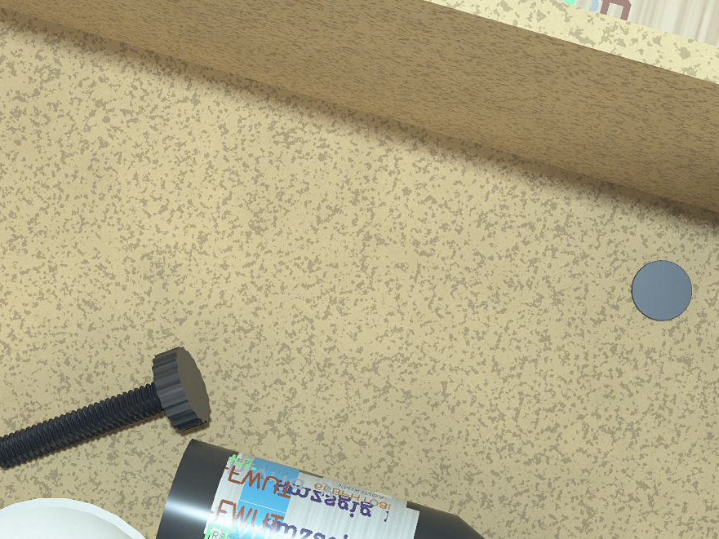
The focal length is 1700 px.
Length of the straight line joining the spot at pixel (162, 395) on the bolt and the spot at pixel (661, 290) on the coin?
185 millimetres

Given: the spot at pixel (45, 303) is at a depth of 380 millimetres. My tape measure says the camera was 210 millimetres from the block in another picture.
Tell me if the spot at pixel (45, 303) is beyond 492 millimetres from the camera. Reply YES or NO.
NO

